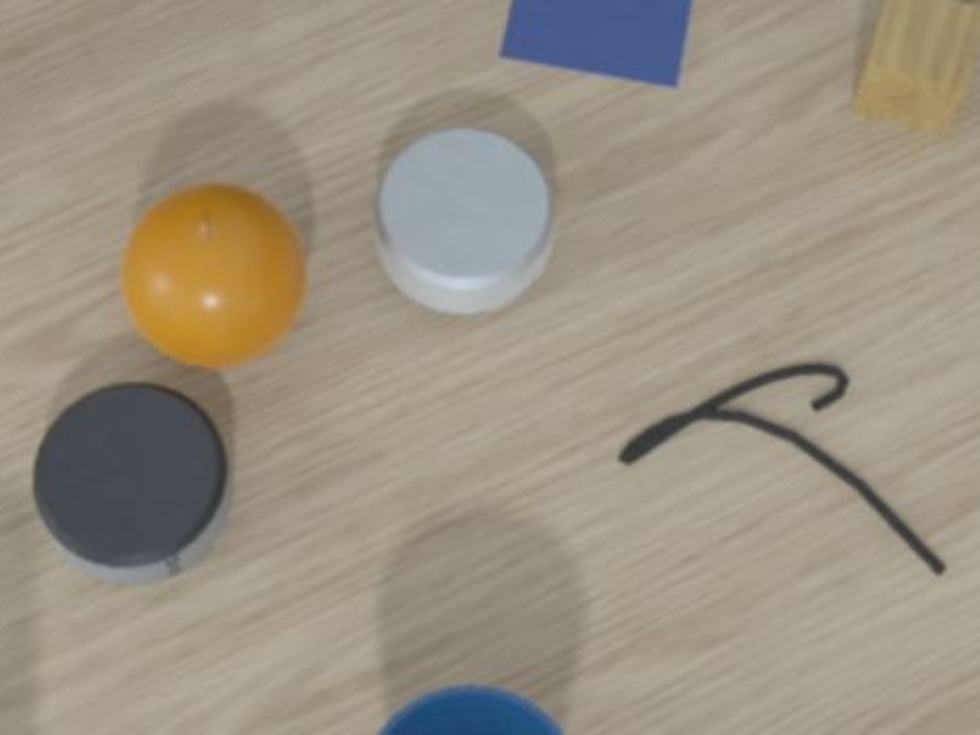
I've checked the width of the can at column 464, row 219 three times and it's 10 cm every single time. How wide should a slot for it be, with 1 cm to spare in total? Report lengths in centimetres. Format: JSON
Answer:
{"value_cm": 11}
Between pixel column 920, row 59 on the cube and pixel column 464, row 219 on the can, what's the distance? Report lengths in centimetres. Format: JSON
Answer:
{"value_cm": 28}
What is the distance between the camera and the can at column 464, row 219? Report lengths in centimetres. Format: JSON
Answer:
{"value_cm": 113}
